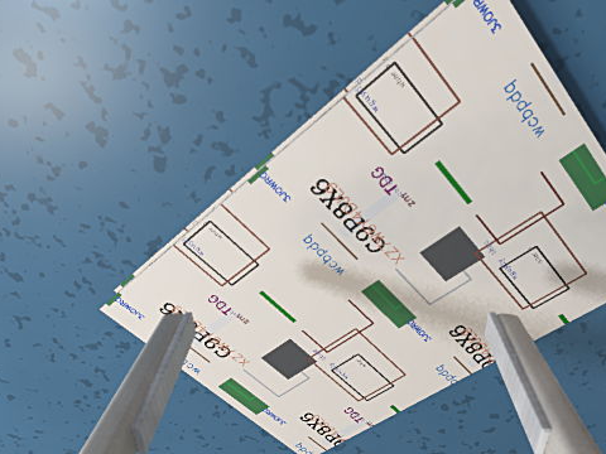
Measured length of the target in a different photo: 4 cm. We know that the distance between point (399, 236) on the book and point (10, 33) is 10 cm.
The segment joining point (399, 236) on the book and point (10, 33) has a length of 10 cm.
